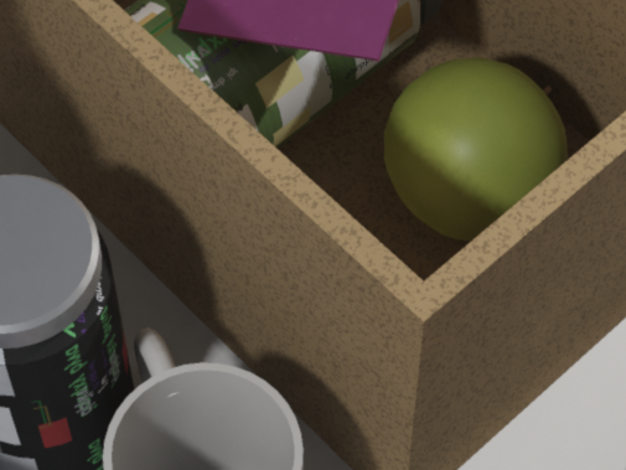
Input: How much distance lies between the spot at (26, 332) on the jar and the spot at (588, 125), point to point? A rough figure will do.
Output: ~0.31 m
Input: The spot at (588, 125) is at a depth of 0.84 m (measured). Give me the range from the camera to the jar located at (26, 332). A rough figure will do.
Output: It's 0.63 m away.
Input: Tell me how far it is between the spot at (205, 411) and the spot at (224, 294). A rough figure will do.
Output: I get 0.06 m.
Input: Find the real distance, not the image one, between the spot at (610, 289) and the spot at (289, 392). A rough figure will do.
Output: 0.14 m
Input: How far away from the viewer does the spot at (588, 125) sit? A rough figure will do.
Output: 0.84 m from the camera.
